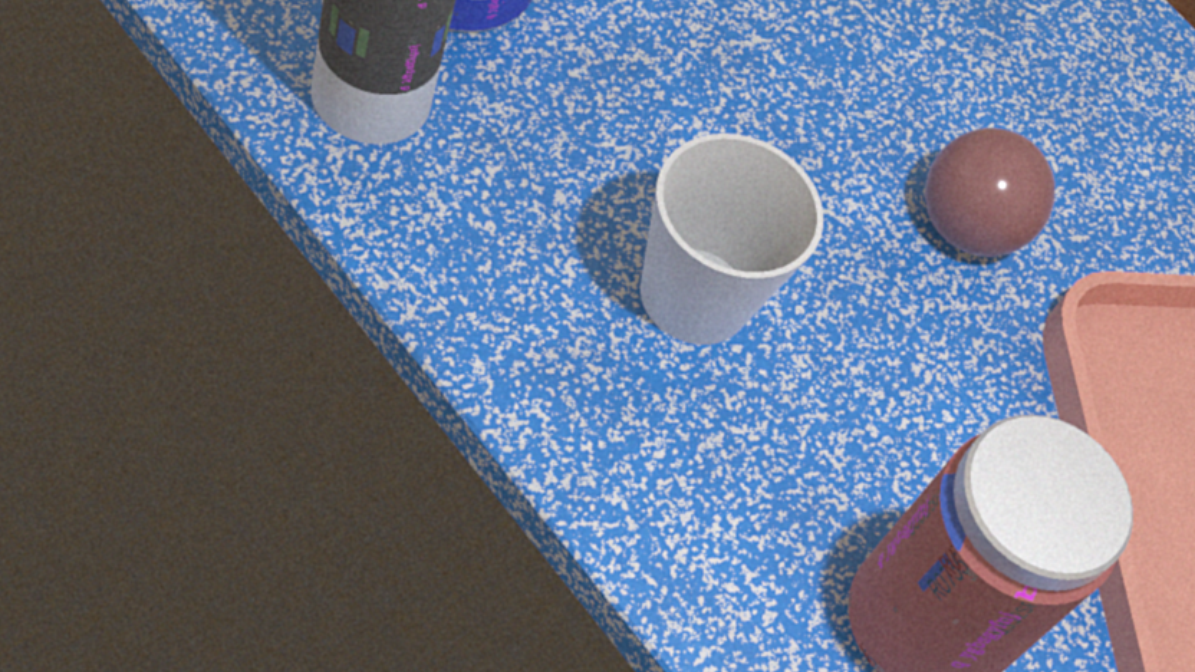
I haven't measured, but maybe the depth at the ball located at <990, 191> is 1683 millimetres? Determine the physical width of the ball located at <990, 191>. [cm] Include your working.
Depth ~ 94.1 cm
Opposite edges: (944, 146), (1035, 237)
Size in the image = sqrt((1035 - 944)**2 + (237 - 146)**2) = 129 px
Focal length ~ 1850 px
Actual size = depth * size in the image / focal length = 94.1 * 129 / 1850 = 6.6 cm
